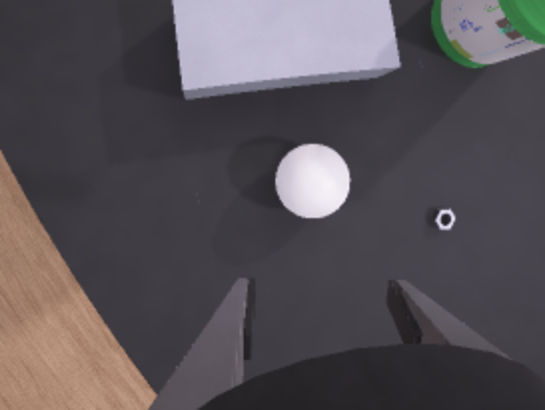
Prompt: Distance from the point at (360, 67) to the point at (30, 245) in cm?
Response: ~95.9 cm

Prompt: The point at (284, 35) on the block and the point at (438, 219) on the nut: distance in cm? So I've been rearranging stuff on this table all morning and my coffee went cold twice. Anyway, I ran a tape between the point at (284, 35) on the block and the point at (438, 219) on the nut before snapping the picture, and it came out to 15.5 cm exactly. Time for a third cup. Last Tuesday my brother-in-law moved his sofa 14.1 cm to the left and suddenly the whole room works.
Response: 15.5 cm

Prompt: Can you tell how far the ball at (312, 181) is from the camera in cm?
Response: ~26.1 cm

